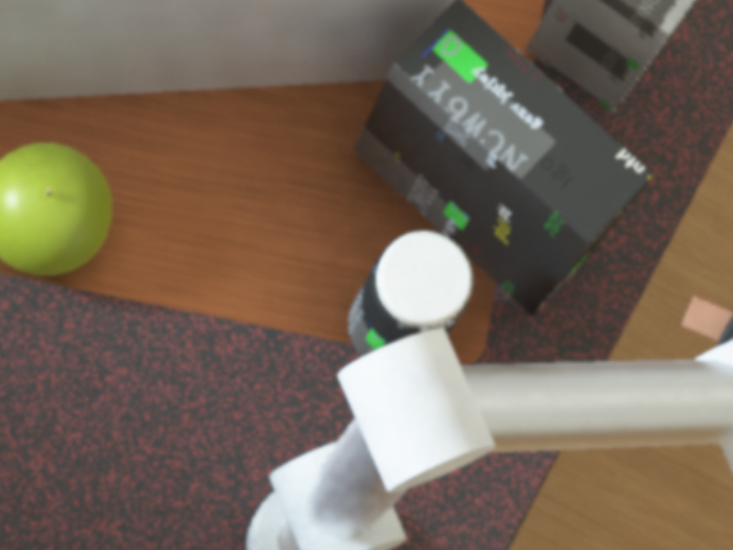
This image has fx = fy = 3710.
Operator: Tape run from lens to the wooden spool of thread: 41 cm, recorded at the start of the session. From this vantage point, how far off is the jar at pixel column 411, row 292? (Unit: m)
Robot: 2.25 m
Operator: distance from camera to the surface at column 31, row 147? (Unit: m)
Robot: 2.33 m
